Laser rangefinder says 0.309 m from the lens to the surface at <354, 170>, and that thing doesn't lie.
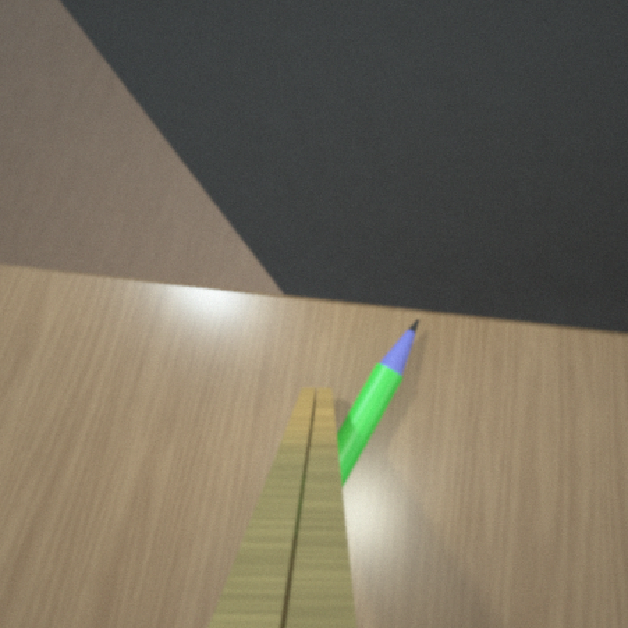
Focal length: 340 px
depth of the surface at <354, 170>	0.309 m
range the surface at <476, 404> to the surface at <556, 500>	0.036 m
